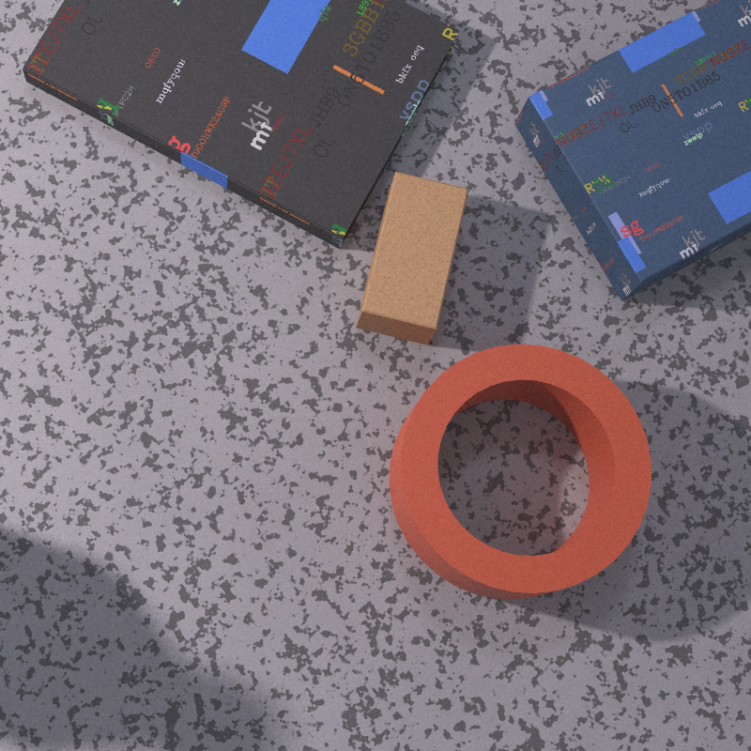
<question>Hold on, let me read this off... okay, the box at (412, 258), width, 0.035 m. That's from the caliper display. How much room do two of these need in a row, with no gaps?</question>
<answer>0.07 m</answer>
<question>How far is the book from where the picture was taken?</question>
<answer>0.749 m</answer>
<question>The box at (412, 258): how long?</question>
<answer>0.072 m</answer>
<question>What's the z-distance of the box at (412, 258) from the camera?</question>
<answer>0.715 m</answer>
